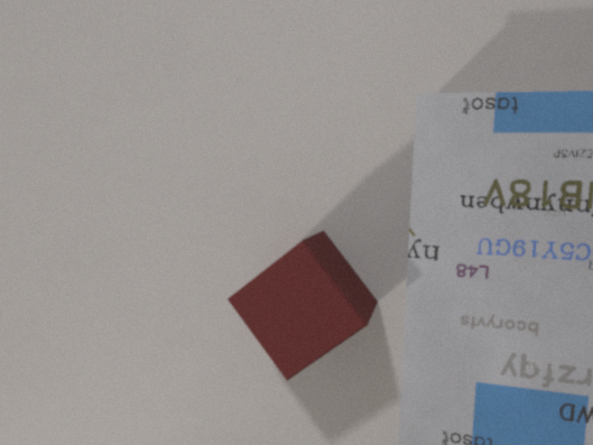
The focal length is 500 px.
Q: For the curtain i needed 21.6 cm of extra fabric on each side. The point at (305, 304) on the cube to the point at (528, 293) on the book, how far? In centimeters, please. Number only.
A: 8.5
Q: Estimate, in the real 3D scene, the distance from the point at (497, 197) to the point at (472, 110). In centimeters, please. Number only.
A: 3.4
